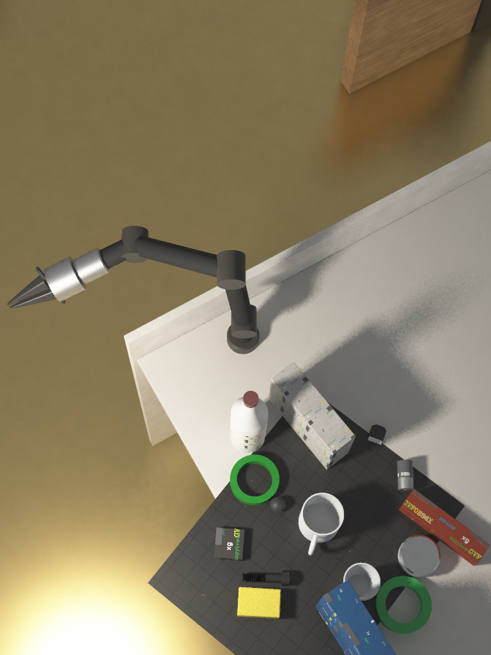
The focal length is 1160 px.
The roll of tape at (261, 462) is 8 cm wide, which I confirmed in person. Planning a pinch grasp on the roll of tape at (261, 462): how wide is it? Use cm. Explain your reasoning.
Physical size = 8.0 cm (your figure)
There's nothing to calculate: the width is 8.0 cm.
